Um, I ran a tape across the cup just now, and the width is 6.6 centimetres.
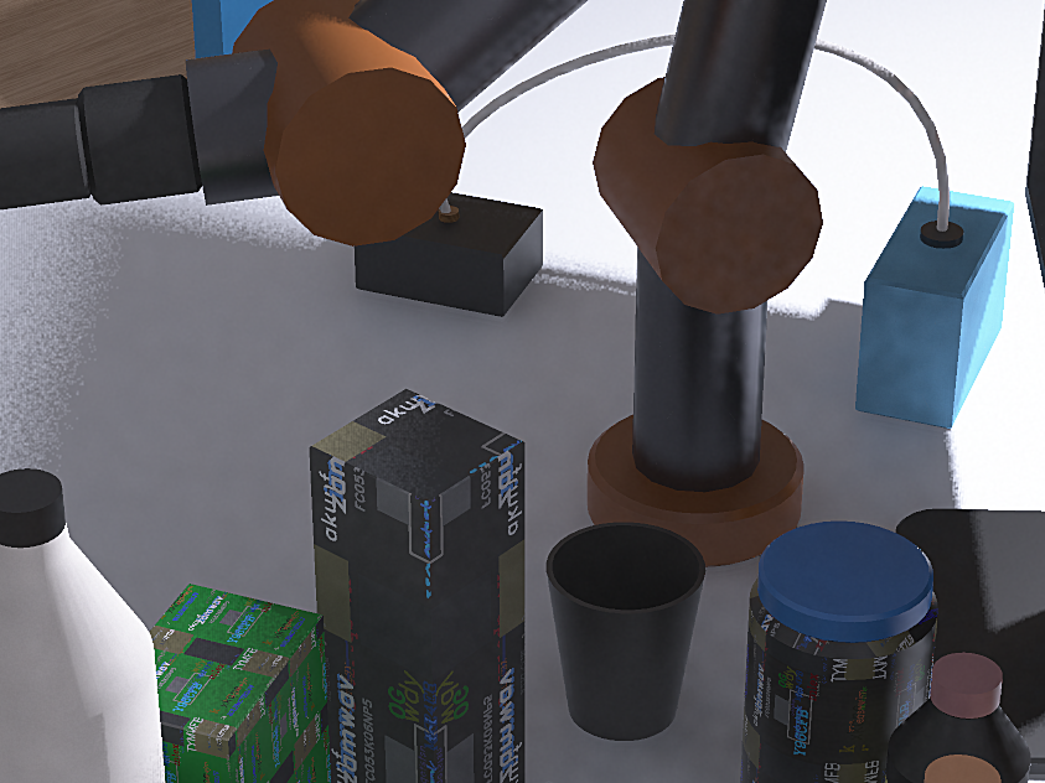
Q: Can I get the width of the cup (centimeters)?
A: 6.6 centimetres
